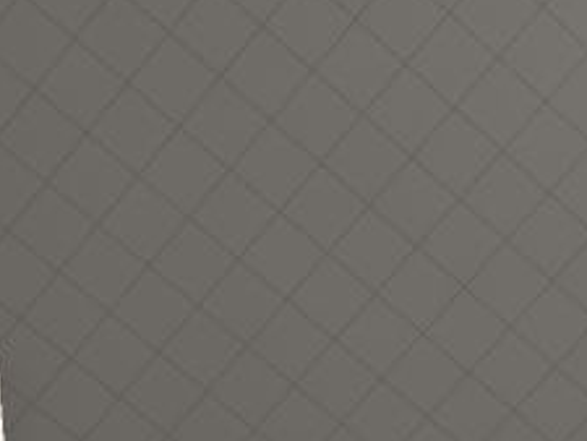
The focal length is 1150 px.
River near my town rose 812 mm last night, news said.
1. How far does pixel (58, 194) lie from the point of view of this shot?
approx. 211 mm
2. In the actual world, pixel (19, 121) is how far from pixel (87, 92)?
approx. 13 mm
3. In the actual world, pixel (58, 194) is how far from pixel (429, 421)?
approx. 80 mm
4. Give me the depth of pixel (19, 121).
approx. 209 mm
